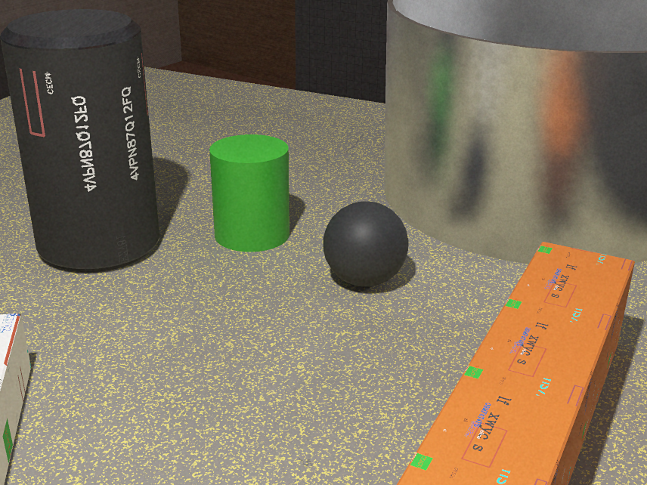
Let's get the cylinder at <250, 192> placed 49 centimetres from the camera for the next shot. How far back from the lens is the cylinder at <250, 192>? 46 centimetres
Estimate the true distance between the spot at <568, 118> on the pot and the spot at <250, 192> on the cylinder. 16 centimetres
